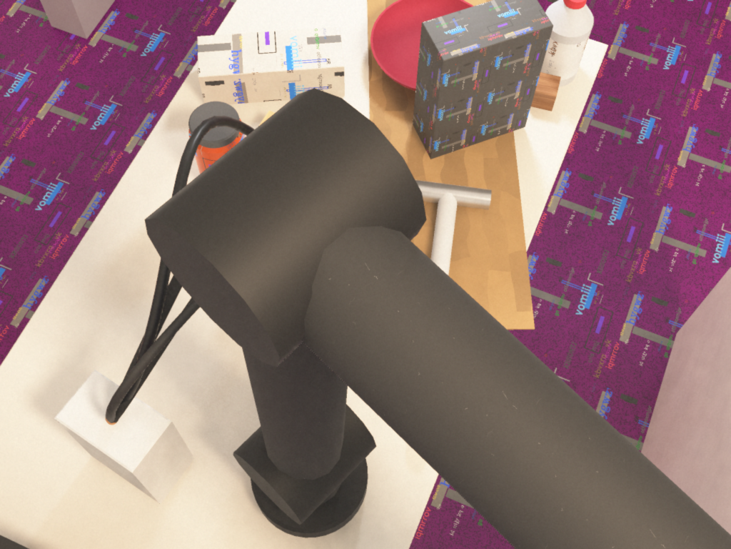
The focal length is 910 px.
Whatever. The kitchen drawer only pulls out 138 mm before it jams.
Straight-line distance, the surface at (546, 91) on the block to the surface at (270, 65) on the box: 383 mm.
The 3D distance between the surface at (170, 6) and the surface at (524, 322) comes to 1637 mm.
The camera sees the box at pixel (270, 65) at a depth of 1244 mm.
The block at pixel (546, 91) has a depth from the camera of 1264 mm.
